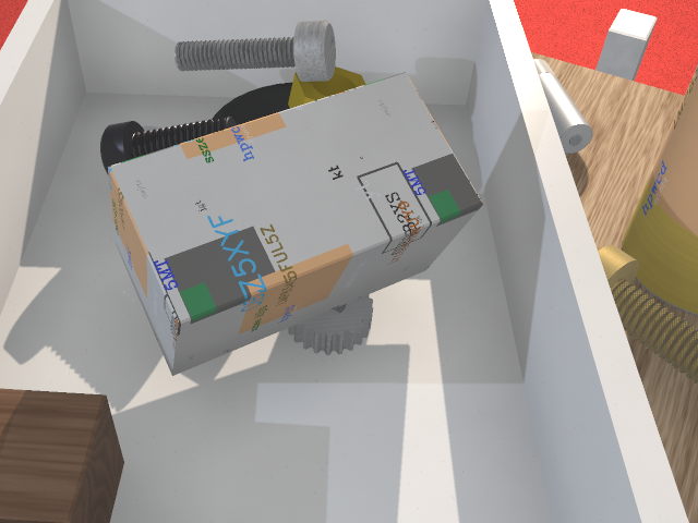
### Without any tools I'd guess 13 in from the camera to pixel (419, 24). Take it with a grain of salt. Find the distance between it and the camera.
Around 17.8 in

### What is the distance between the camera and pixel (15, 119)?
Around 14.3 in

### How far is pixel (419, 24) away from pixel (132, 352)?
Around 9.7 in

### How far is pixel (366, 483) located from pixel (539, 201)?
Around 5.3 in

